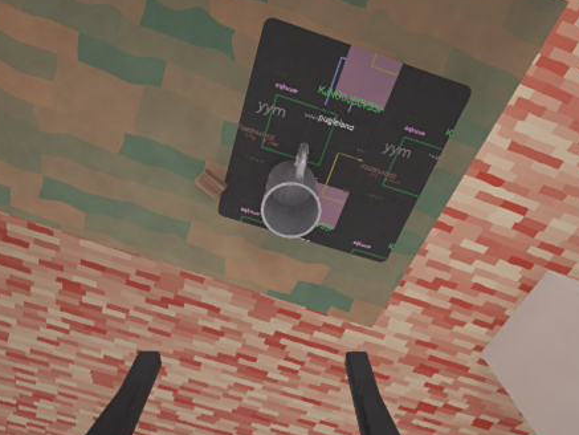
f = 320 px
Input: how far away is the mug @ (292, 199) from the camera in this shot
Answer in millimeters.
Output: 479
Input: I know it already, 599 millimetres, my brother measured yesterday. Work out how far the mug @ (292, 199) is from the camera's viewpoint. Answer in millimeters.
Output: 599
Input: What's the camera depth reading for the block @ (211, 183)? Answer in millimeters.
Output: 570
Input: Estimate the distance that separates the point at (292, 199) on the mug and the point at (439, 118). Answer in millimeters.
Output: 285
